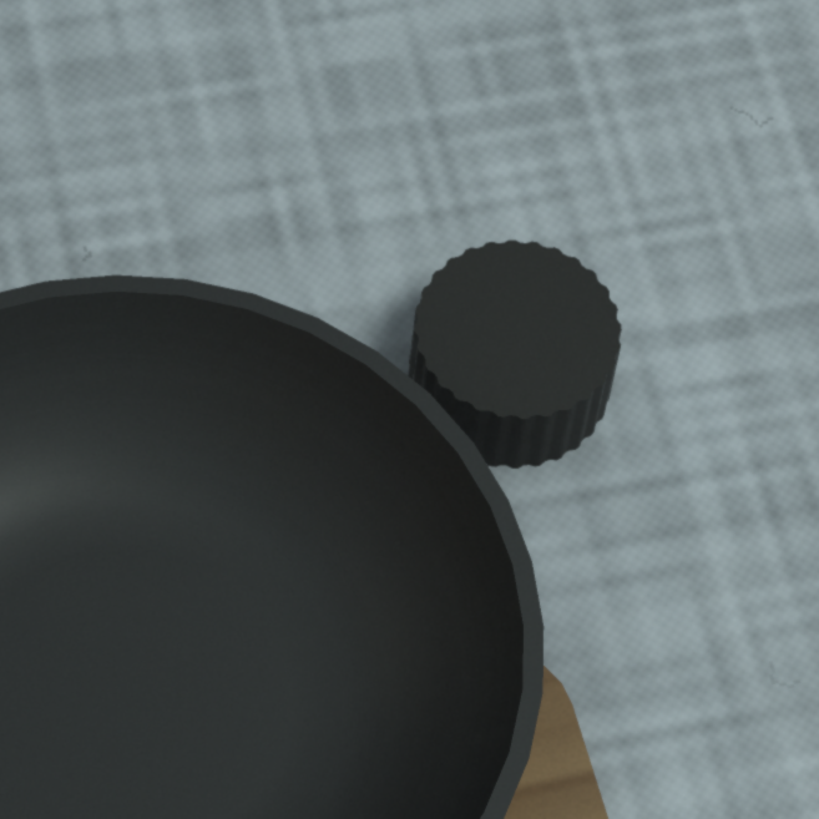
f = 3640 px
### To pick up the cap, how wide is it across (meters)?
I'd estimate 0.033 meters.

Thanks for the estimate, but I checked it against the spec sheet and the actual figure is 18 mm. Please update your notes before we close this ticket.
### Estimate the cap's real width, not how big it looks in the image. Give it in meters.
The answer is 0.018 meters.

